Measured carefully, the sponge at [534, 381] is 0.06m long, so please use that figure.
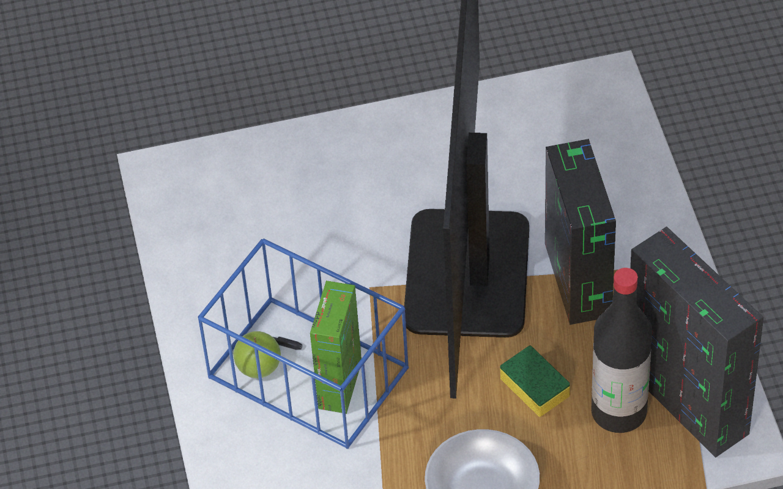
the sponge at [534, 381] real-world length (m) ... 0.06
